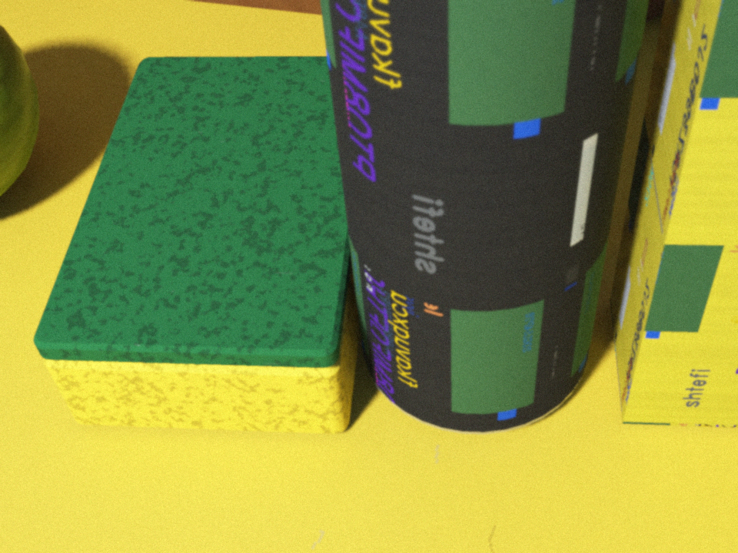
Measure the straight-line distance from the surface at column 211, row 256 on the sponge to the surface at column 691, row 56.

about 110 mm

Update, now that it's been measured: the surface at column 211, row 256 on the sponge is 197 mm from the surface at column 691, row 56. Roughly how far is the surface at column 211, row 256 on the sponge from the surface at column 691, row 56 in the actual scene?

197 mm

